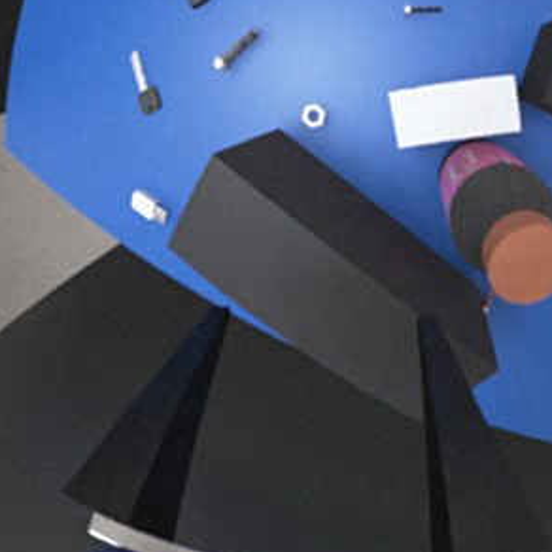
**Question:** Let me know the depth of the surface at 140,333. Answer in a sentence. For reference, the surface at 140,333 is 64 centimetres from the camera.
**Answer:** Along the camera's viewing axis, the surface at 140,333 is 64 centimetres out.

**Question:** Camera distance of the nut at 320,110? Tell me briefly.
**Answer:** The camera depth at the nut at 320,110 is 19.6 centimetres.

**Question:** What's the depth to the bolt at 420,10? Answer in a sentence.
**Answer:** Along the camera's viewing axis, the bolt at 420,10 is 14.5 centimetres out.

